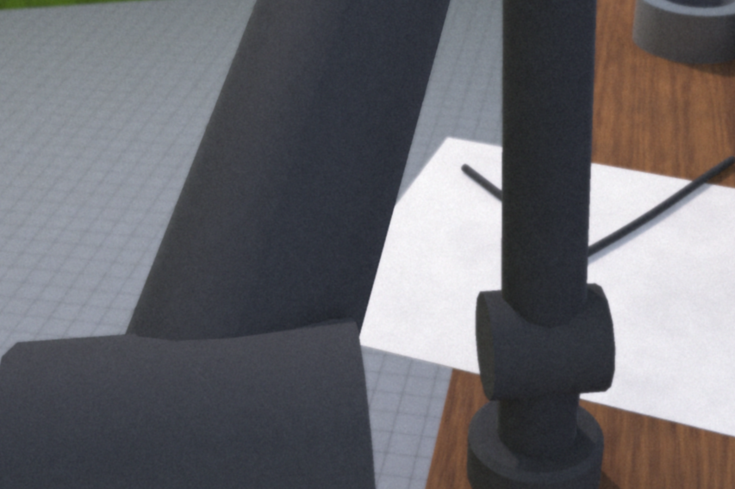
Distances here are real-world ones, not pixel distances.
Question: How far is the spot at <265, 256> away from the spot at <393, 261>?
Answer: 643 millimetres

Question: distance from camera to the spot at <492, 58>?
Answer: 3111 millimetres

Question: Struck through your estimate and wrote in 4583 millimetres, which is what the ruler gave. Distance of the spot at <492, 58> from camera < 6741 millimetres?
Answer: yes

